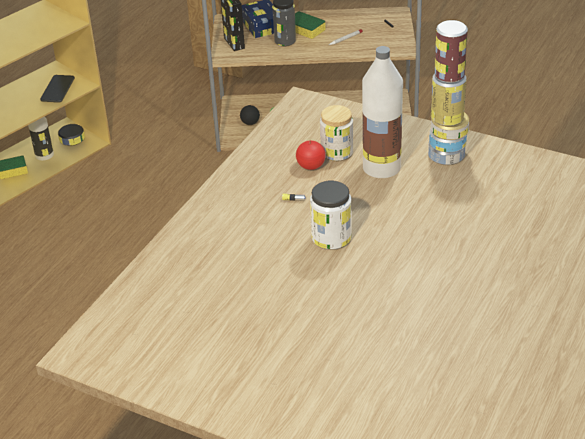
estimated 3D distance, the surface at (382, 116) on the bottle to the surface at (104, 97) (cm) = 178
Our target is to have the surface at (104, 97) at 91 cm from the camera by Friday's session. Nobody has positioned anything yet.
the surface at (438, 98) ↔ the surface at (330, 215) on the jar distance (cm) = 40
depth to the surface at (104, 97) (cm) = 414
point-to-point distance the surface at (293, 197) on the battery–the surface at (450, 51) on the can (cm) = 47
